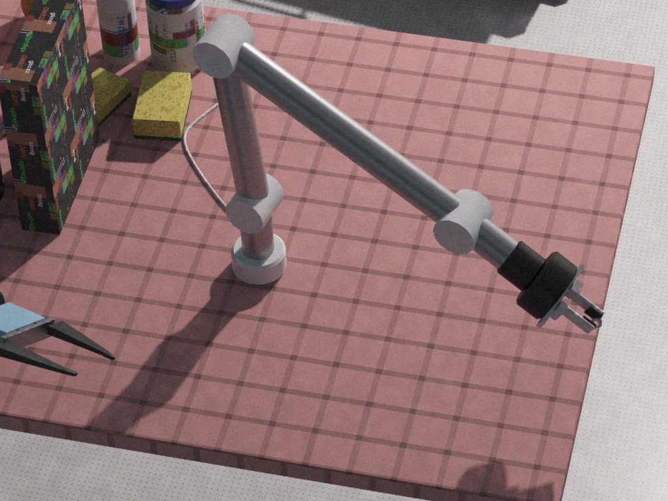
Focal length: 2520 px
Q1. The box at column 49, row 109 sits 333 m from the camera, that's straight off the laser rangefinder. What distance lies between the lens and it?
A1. I think there's been a mix-up: it looks like 333 centimeters, not 333 m.

